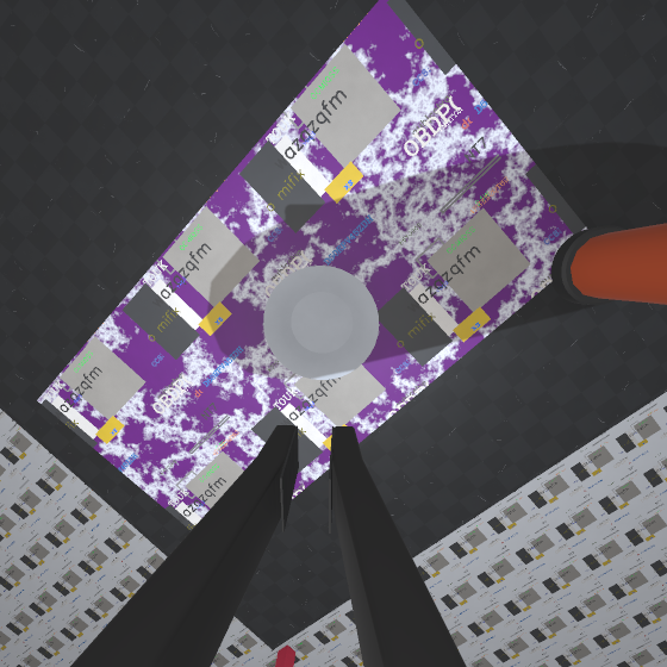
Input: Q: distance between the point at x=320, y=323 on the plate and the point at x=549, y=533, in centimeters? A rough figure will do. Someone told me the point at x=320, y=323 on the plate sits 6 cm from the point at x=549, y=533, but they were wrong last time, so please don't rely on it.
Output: 157 cm
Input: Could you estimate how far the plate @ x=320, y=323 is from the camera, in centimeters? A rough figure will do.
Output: 37 cm
